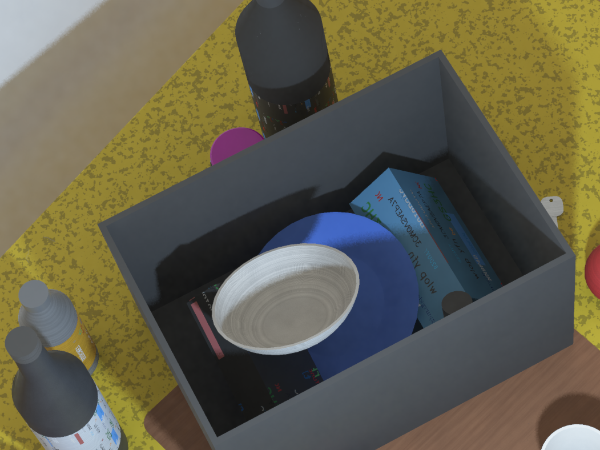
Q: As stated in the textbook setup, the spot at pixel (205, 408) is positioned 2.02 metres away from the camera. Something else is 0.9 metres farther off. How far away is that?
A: 2.92 metres.
